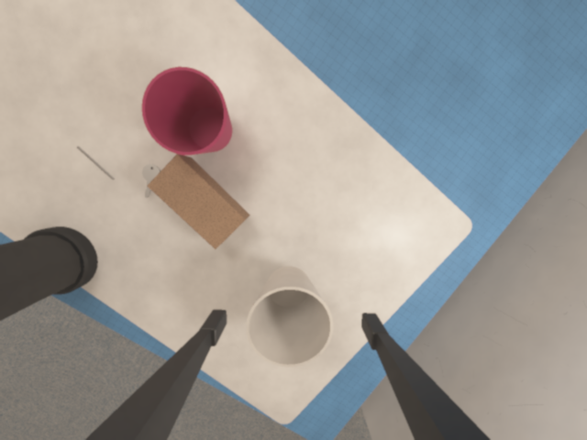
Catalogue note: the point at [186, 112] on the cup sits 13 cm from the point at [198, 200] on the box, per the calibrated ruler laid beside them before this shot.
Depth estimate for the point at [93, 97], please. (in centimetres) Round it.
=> 37
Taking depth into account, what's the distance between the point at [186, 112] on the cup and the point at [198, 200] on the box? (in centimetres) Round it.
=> 13
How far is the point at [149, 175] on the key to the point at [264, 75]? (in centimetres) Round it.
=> 23
